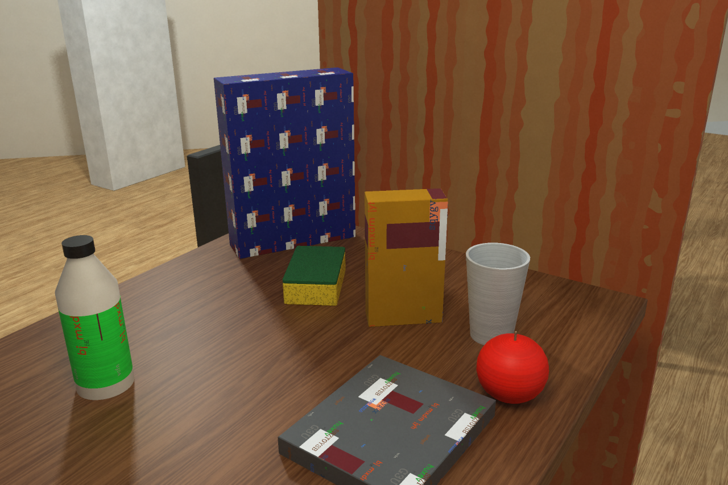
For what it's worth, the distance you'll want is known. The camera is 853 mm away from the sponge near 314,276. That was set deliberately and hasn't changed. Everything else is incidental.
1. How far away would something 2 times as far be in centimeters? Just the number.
170.6
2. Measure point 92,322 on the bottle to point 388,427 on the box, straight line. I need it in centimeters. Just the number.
30.2
